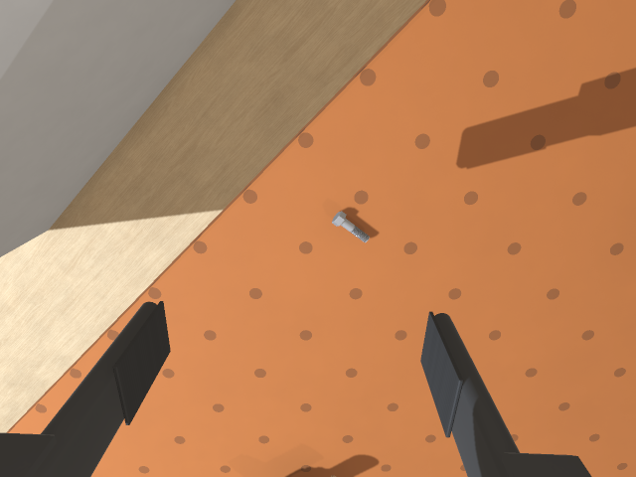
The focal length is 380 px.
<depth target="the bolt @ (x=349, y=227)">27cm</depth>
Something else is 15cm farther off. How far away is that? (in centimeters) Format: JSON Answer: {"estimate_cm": 42}
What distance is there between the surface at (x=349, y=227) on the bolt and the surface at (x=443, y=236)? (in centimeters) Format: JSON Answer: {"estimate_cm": 7.2}
